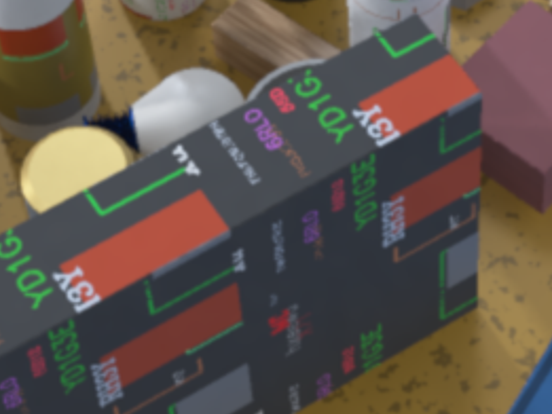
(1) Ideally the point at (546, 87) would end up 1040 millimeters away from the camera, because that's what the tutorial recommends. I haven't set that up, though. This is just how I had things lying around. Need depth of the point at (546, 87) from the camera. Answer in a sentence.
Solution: Relative to the camera, the point at (546, 87) sits at a depth of 1314 millimeters.
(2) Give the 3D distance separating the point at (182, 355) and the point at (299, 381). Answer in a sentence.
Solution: The Euclidean distance from the point at (182, 355) to the point at (299, 381) measures 100 millimeters.
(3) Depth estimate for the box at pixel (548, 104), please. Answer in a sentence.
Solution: The distance between the lens and the box at pixel (548, 104) is 1308 millimeters.
